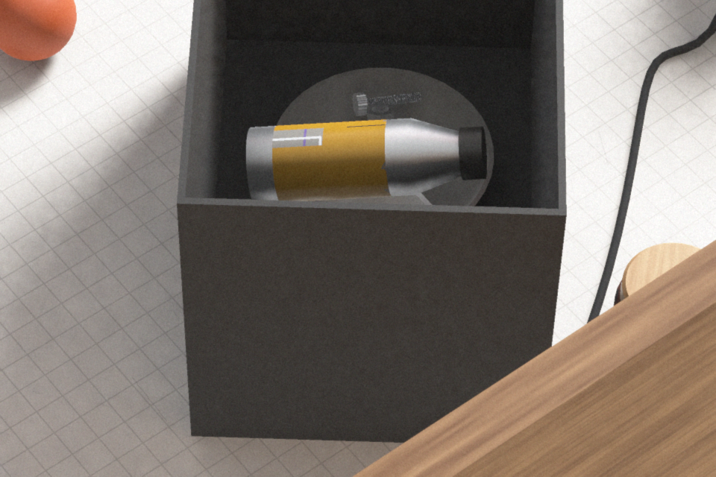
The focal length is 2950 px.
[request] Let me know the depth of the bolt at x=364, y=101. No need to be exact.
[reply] 1.8m
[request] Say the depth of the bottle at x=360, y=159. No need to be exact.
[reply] 1.7m
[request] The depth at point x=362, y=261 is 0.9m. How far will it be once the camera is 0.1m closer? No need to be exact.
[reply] 0.8m
